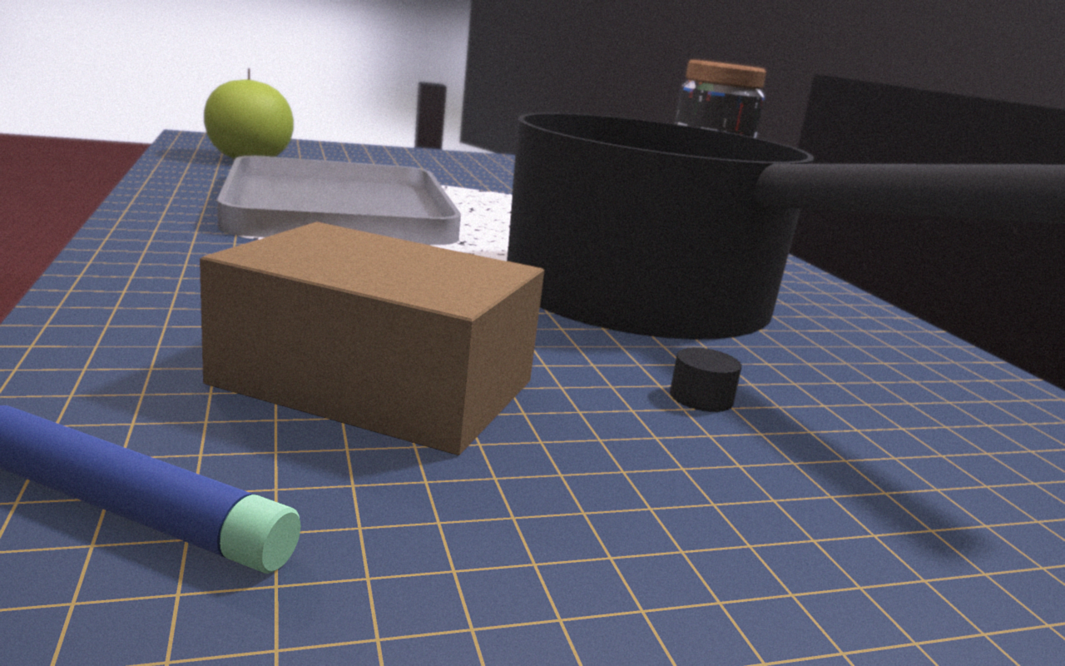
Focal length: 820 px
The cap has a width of 2.7 cm.
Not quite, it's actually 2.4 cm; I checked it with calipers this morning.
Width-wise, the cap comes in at 2.4 cm.
